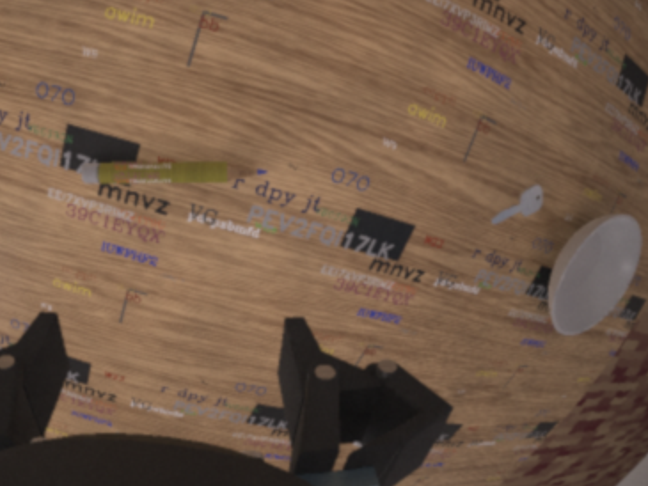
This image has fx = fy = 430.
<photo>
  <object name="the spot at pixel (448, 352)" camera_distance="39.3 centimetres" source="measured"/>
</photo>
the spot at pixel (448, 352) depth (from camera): 39.3 centimetres
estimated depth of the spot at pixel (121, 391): 34 centimetres
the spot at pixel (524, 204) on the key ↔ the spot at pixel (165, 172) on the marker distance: 27.7 centimetres
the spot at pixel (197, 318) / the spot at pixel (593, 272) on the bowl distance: 38.6 centimetres
